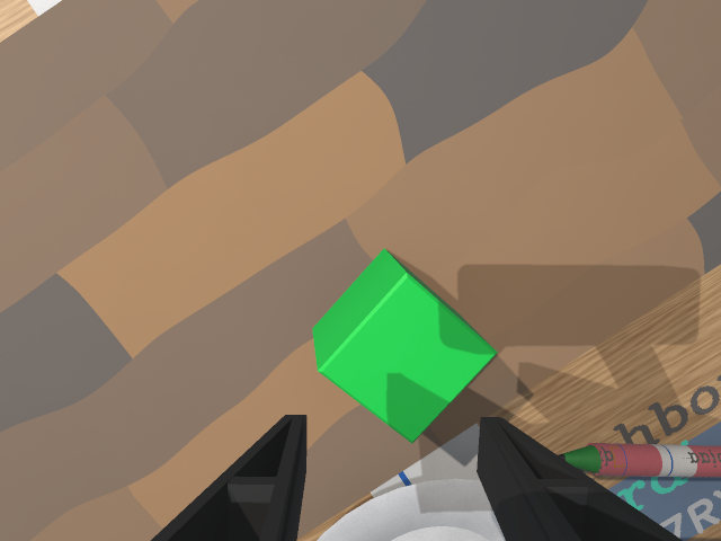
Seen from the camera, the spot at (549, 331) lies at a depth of 0.247m.
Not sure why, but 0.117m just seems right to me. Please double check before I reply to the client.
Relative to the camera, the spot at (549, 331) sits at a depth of 0.247m.
